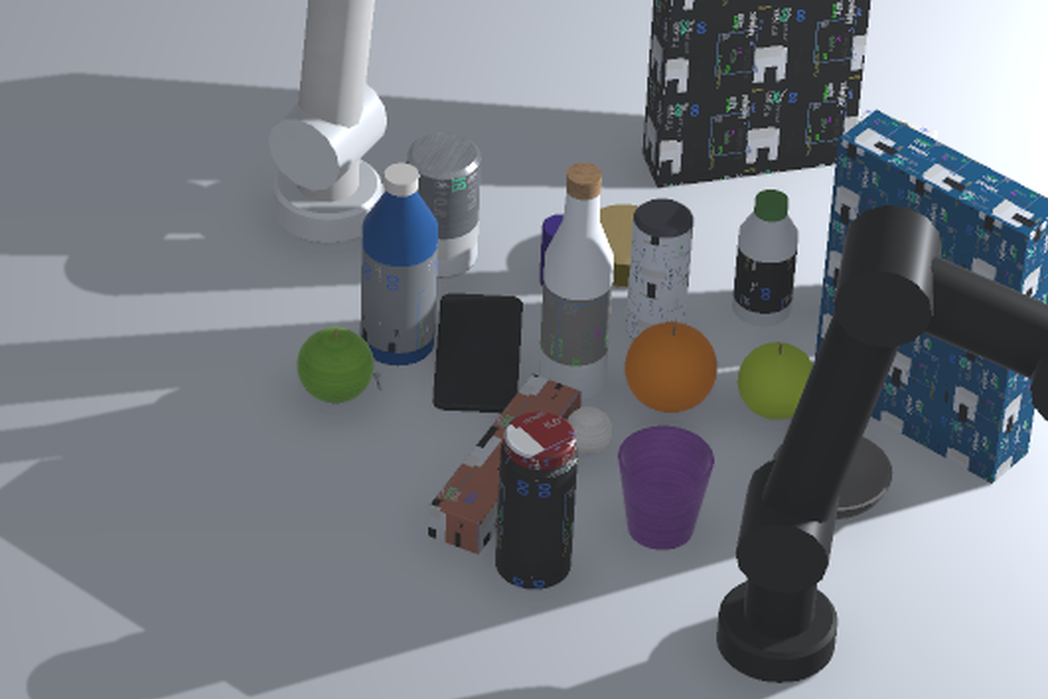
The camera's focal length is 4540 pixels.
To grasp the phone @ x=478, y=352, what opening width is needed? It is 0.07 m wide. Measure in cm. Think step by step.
Real size = 7.0 cm (given)
So the width is 7.0 cm.
